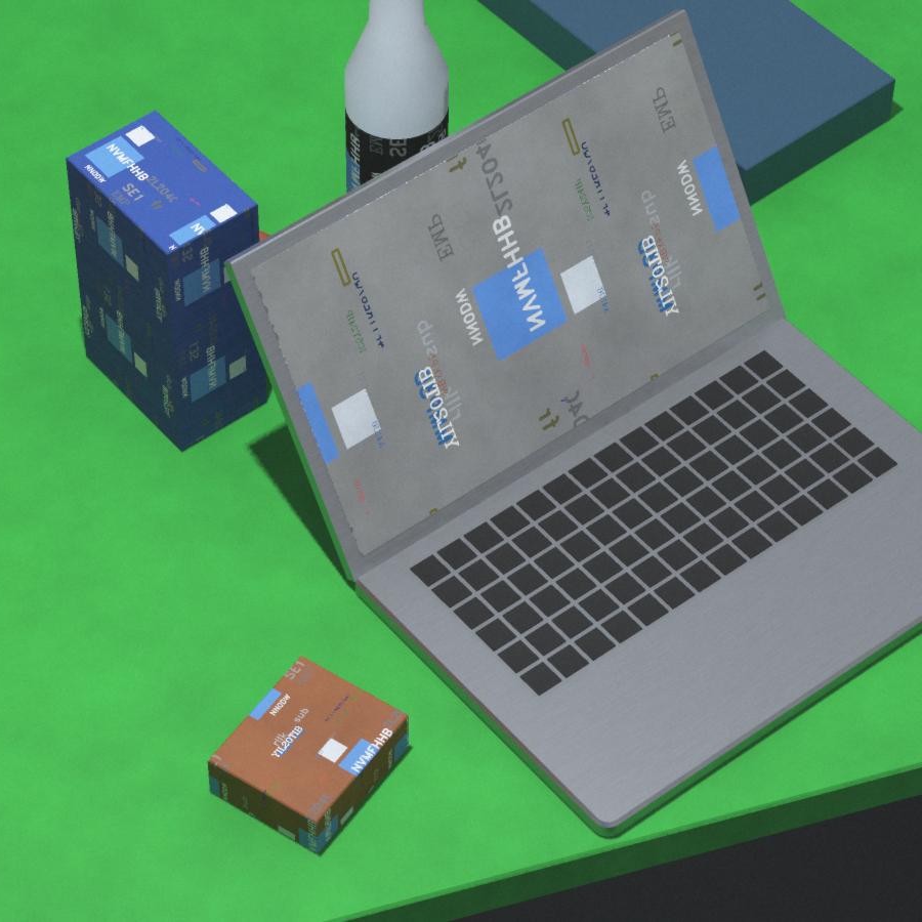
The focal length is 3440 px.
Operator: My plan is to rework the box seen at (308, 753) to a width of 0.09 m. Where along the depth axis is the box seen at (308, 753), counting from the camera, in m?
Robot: 1.8
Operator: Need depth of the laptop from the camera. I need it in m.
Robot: 1.96
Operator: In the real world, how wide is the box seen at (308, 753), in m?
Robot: 0.08
